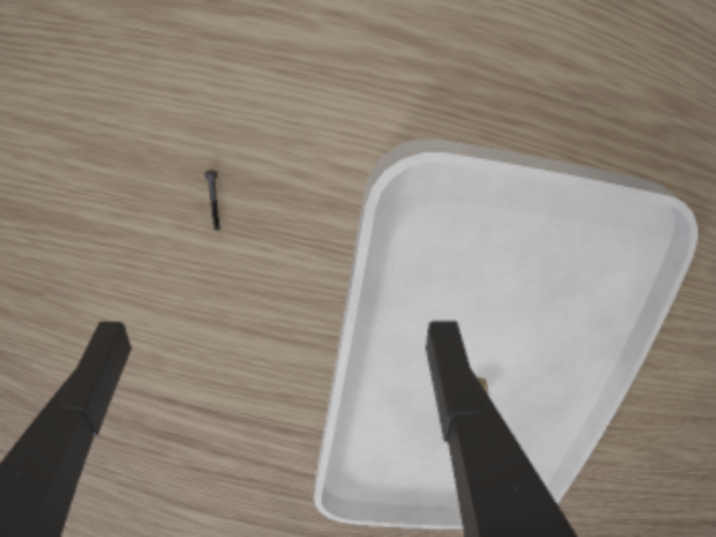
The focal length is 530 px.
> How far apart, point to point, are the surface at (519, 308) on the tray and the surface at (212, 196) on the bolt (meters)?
0.143
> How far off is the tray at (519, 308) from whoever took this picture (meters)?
0.235
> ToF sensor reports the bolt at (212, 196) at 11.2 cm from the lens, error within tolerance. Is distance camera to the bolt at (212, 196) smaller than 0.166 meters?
yes
